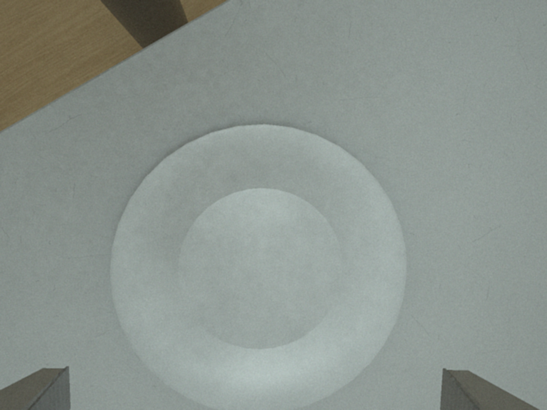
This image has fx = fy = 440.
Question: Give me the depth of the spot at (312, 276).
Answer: 39.6 centimeters

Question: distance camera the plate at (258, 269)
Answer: 39.1 centimeters

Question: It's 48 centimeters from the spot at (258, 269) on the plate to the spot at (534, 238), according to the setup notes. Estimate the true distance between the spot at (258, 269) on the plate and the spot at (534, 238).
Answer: 48 centimeters

